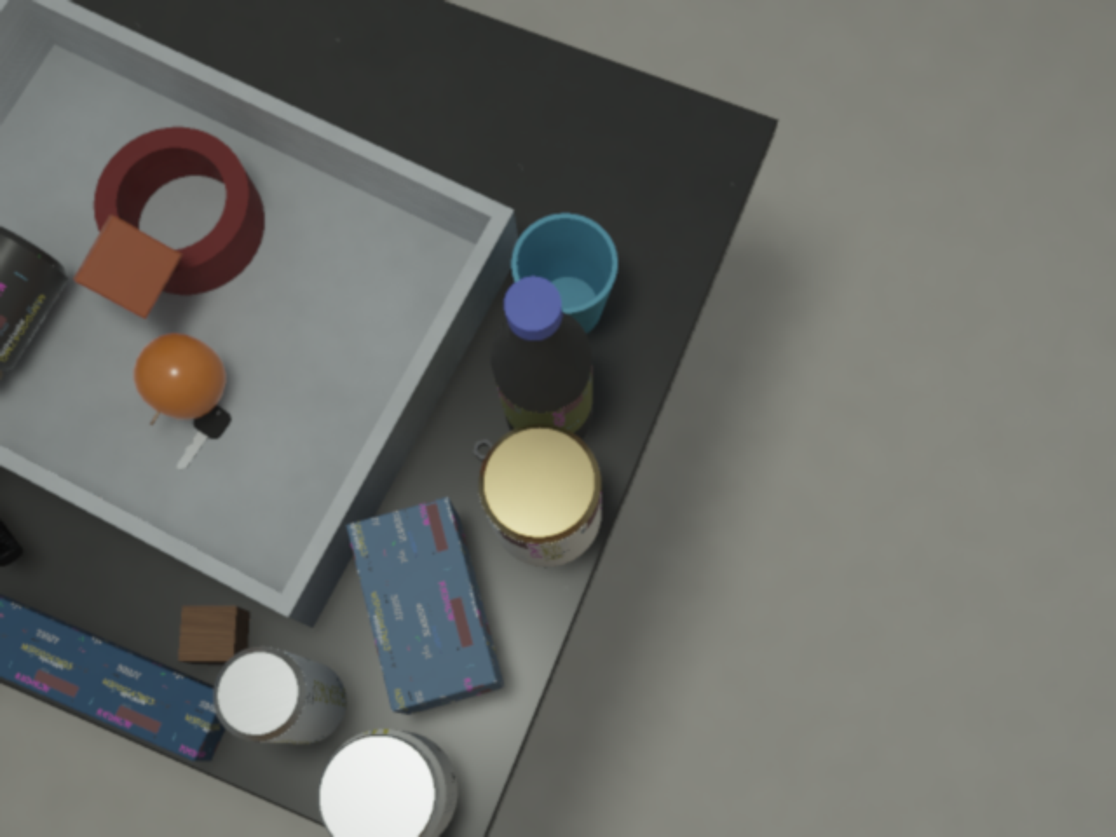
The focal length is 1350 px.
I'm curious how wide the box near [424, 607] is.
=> 2.7 inches
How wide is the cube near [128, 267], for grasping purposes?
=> 2 inches
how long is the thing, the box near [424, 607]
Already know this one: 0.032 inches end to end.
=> About 4.8 inches, going by the photo. Is 0.032 inches a typo?
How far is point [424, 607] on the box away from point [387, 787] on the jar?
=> 4.3 inches
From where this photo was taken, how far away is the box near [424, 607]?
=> 32.7 inches
